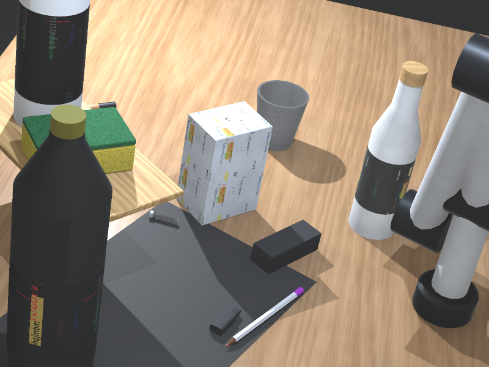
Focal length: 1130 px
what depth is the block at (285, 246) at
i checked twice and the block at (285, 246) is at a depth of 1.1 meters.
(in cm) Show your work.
Distance from the camera ≈ 110.0 cm (given)
There's nothing to calculate: the depth is 110.0 cm.
